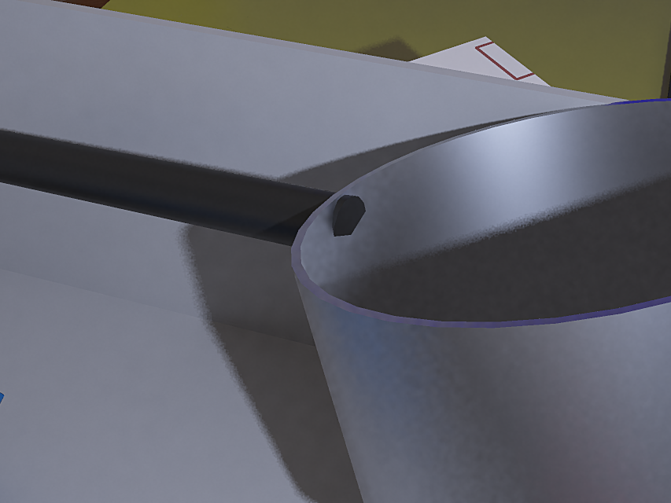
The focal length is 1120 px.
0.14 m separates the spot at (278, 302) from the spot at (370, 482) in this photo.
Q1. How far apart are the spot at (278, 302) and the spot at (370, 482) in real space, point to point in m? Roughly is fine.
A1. 0.14

